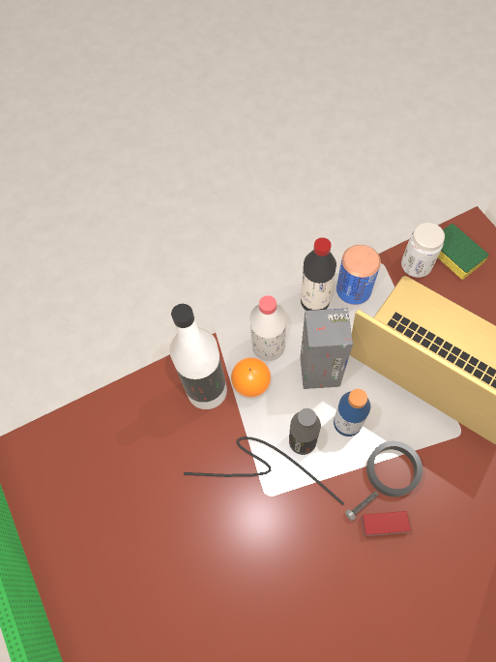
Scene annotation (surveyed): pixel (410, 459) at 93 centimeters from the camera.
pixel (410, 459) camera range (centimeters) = 93
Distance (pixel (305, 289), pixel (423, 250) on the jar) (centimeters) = 24.6
